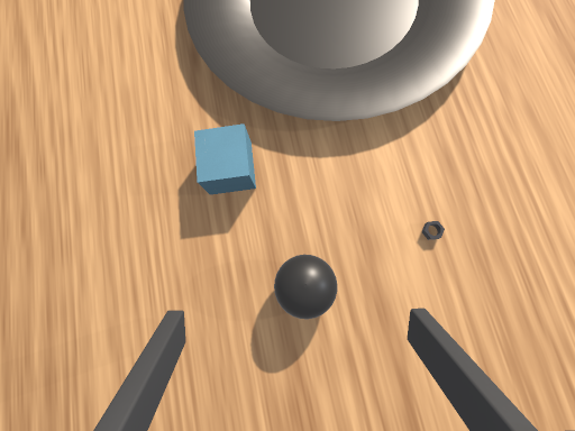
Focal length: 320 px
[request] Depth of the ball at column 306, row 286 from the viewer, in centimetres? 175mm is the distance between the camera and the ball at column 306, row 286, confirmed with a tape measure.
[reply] 17.5 centimetres.
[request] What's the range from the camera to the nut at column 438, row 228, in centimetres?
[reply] 21.3 centimetres.
